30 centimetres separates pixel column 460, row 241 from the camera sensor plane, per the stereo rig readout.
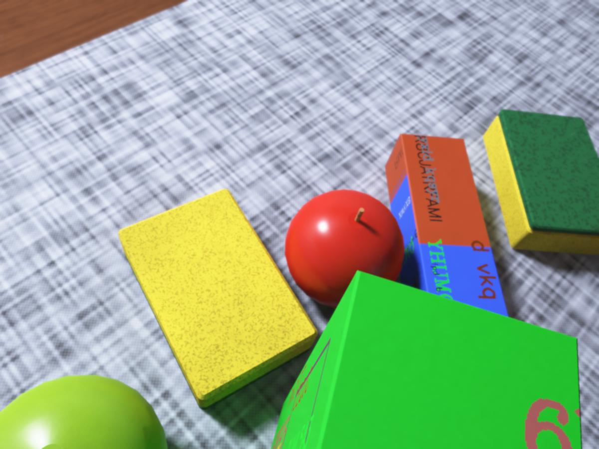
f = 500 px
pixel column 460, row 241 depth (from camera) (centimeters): 30
